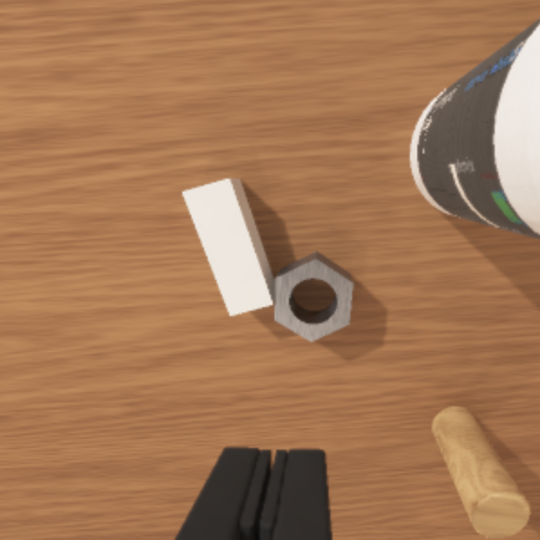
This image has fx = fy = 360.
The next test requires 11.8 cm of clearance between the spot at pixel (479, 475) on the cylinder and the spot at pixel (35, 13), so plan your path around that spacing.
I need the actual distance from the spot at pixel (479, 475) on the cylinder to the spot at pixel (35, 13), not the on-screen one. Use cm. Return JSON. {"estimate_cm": 29.4}
